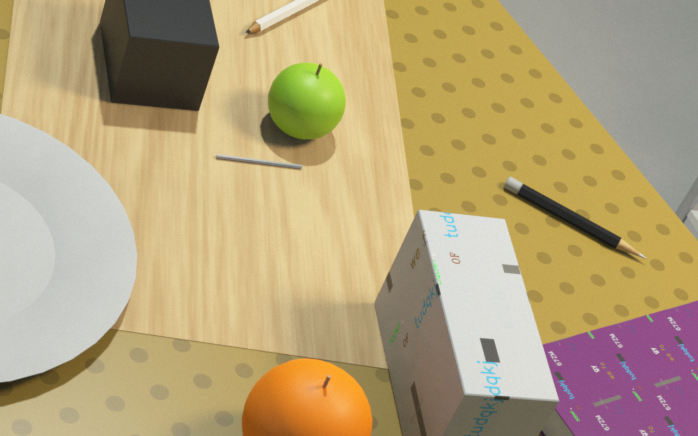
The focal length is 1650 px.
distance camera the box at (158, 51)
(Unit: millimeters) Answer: About 1214 millimetres.
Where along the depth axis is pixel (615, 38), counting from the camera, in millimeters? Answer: It's 3033 millimetres away.
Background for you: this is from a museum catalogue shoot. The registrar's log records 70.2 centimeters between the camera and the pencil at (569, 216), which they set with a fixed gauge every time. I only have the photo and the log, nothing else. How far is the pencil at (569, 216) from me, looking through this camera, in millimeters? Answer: It's 702 millimetres.
